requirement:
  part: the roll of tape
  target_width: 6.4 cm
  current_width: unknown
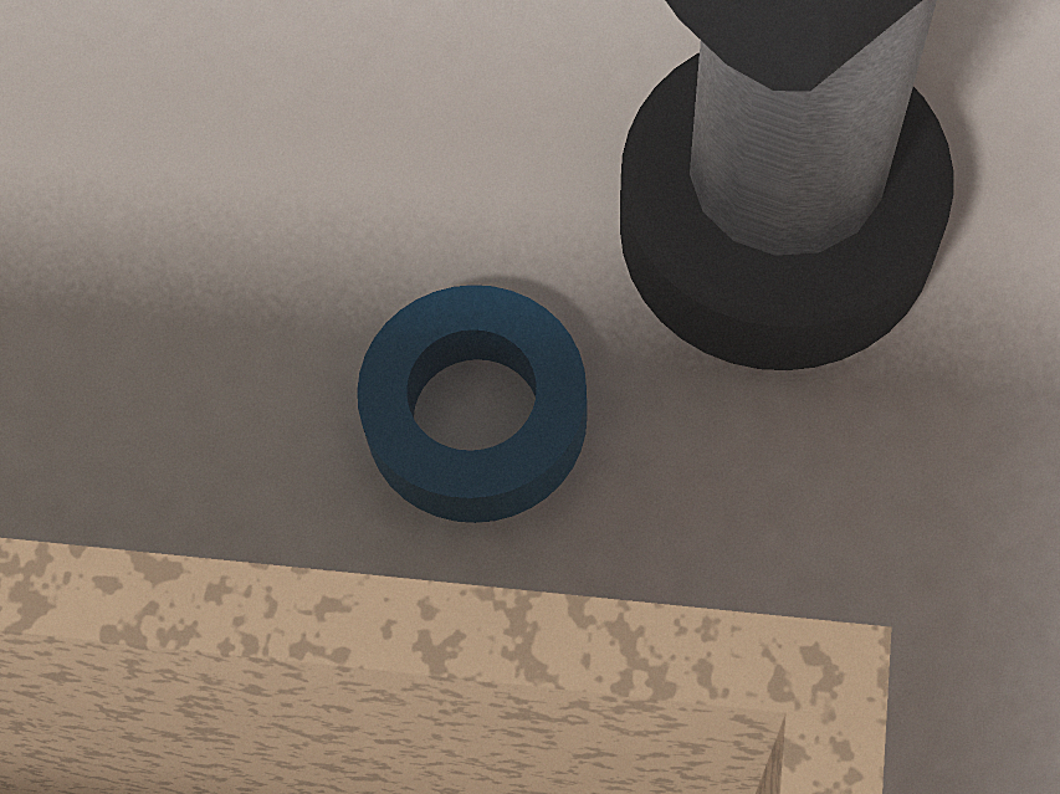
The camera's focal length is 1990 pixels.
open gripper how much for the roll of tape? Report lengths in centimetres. around 5.6 centimeters
